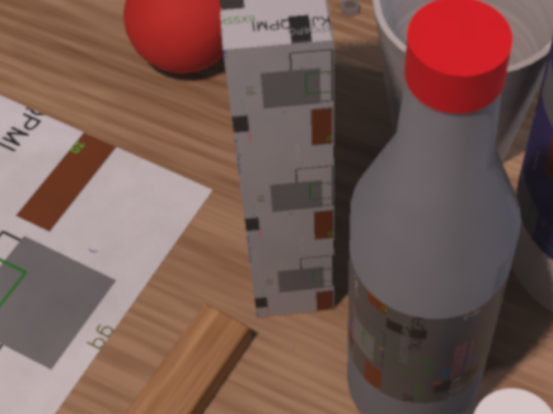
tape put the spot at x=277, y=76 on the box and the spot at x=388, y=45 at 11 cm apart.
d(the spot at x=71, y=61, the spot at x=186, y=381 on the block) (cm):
18.5
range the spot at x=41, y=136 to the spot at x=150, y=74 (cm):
5.9
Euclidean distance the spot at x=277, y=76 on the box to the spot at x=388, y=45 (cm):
11
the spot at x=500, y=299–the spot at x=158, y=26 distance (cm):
21.5
